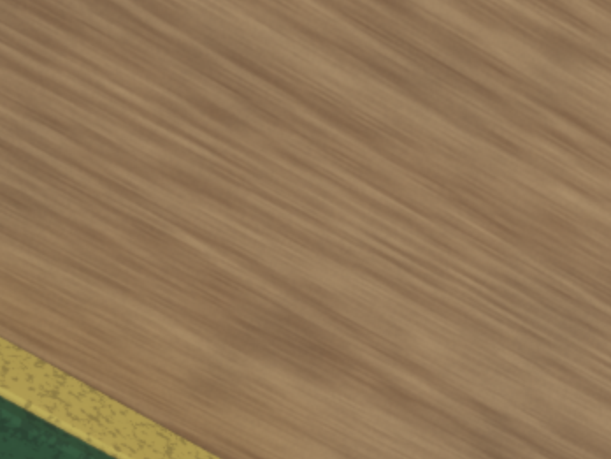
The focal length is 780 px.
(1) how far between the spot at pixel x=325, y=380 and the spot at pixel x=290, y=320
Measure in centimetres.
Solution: 1.6 centimetres.
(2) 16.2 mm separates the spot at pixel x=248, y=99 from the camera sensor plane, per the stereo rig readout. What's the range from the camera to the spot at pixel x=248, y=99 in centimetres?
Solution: That 16.2 mm doesn't fit this picture. I'd estimate 16.2 centimetres.
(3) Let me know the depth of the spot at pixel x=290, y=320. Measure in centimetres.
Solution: 17.1 centimetres.
